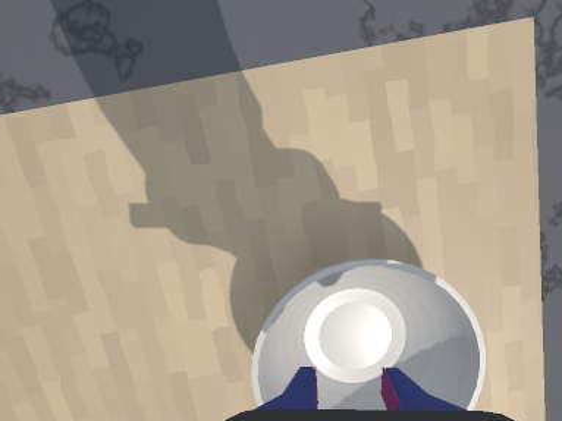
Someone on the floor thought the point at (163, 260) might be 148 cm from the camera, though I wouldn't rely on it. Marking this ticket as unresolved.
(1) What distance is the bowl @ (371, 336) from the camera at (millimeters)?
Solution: Somewhere near 205mm.
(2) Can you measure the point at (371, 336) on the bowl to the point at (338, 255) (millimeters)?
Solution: approx 54mm
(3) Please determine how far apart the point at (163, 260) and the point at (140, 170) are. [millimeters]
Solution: Approximately 51mm.
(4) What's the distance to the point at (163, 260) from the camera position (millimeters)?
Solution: 210mm from the camera.
